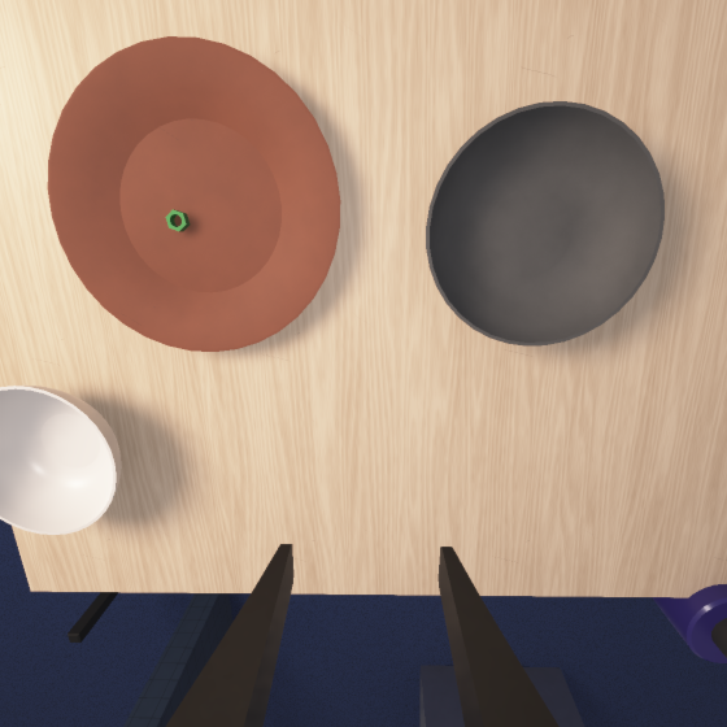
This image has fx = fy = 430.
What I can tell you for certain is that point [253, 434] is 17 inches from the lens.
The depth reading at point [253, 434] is 17 inches.
